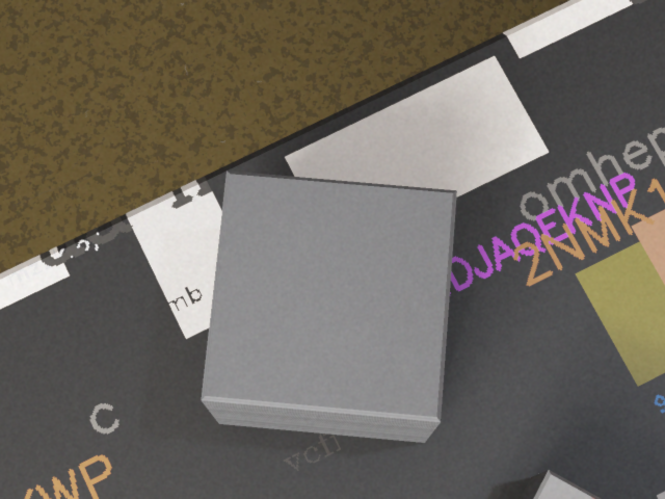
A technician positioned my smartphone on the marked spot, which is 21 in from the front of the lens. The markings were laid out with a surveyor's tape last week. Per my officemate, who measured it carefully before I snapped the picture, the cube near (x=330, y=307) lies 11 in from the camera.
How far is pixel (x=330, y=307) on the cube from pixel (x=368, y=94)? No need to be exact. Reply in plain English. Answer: It comes to 32 in.
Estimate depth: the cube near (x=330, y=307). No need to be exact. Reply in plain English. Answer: 11 in from the camera.
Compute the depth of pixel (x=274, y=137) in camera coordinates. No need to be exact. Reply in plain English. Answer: It's 42 in away.
